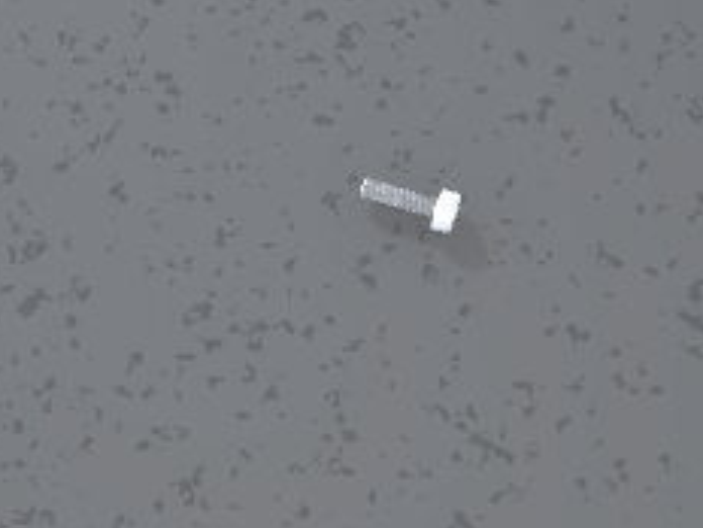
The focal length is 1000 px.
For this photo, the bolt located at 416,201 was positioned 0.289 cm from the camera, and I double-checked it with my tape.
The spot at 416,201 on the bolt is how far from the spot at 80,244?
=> Around 0.101 metres.
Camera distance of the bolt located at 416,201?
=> That 0.289 cm doesn't fit this picture. I'd estimate 0.289 metres.
